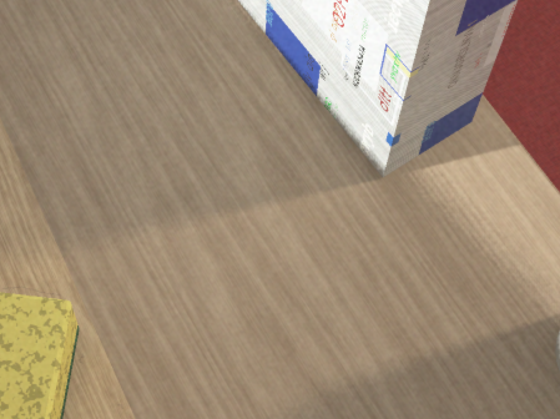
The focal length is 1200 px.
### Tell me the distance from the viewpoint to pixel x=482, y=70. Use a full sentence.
The depth of pixel x=482, y=70 is 584 mm.

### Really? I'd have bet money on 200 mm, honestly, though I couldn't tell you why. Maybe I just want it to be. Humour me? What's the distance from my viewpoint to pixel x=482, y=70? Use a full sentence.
The z-distance from the camera to pixel x=482, y=70 is 584 mm.

